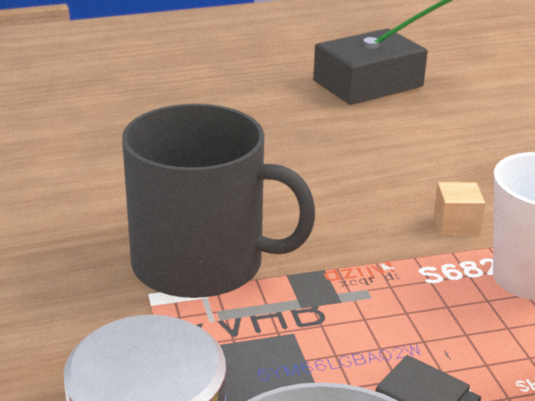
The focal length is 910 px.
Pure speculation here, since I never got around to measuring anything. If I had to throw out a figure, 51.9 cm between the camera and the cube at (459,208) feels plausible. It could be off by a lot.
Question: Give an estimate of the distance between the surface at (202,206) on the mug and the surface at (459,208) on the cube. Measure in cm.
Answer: About 19.7 cm

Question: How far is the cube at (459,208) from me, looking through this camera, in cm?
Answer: About 64.2 cm

